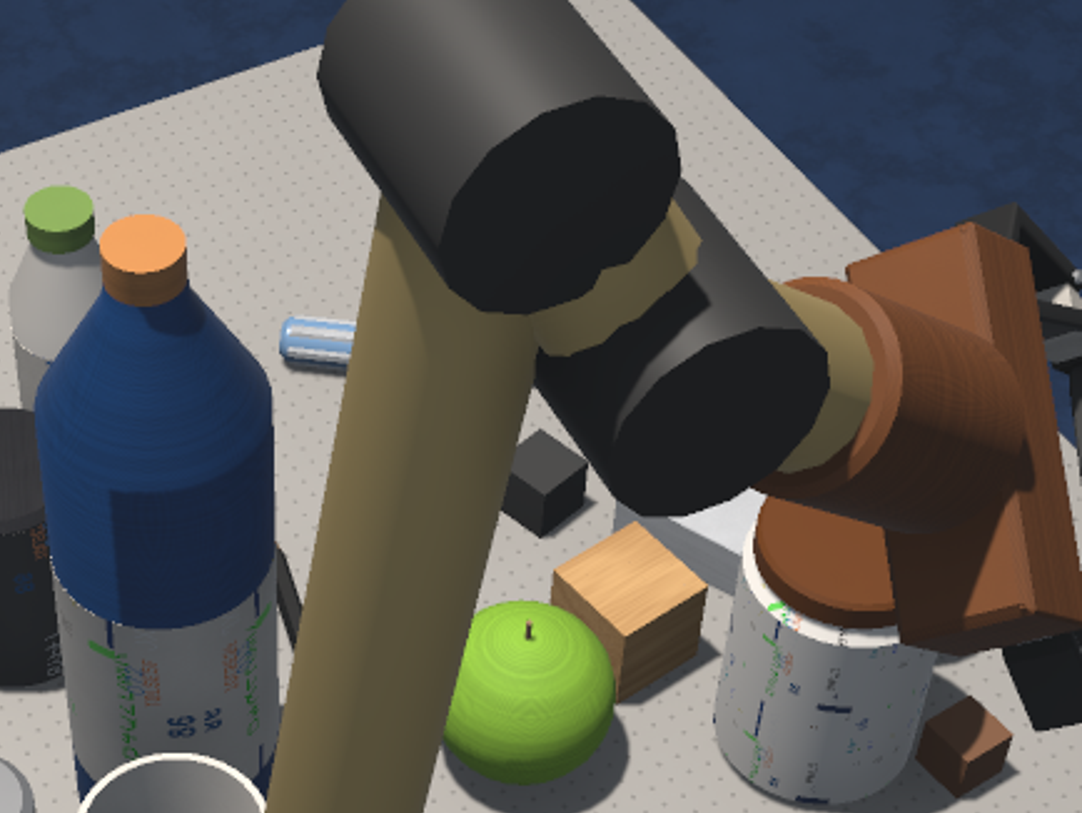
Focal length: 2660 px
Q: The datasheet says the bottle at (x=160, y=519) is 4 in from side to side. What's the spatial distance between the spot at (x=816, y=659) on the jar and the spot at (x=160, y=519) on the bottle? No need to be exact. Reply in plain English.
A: It comes to 13 in.
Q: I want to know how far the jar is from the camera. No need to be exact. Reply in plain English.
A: The depth is 51 in.
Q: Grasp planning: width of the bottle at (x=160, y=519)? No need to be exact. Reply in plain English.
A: 4 in wide.
